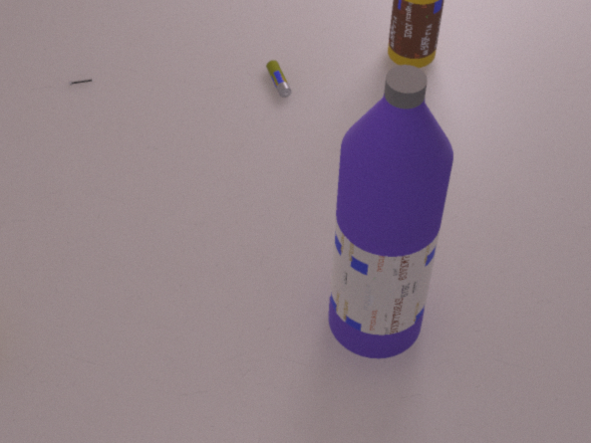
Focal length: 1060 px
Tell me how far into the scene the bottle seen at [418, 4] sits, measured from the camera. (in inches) approximately 45.7 inches
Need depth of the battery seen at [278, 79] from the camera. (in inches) approximately 47.2 inches
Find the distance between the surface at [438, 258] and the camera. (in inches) approximately 41.8 inches
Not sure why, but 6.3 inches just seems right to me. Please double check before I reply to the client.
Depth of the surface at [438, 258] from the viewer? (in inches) approximately 41.8 inches
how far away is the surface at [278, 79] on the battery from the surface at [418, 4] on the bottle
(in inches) approximately 6.9 inches
